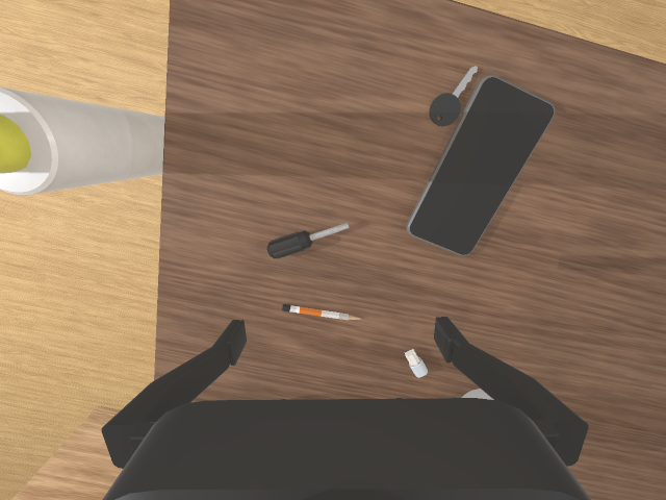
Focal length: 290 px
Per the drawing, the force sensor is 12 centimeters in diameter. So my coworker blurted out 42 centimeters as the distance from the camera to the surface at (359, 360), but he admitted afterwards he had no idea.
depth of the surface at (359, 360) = 34.7 centimeters.
